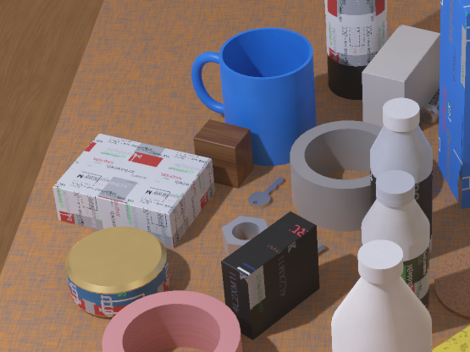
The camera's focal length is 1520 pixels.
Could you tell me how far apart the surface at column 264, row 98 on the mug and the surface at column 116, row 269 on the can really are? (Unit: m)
0.22 metres
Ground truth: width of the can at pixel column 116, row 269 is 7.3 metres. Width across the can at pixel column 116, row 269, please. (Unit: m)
About 0.09 metres, going by the photo. Is 7.3 metres a typo?
